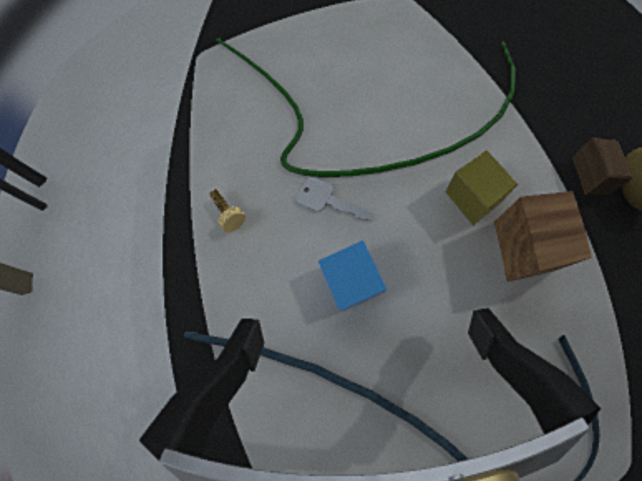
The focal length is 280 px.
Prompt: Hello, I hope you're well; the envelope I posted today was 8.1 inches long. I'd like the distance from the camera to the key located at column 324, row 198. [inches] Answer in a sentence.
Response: The key located at column 324, row 198 is at a depth of 7.5 inches.

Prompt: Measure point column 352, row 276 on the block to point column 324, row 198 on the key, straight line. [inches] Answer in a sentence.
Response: In the real scene, point column 352, row 276 on the block and point column 324, row 198 on the key are separated by 2.5 inches, point to point.

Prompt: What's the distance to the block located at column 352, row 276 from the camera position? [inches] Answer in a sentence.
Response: The camera is separated from the block located at column 352, row 276 by 6 inches.

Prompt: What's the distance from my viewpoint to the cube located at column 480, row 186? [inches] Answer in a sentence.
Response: The depth at the cube located at column 480, row 186 is 5.6 inches.

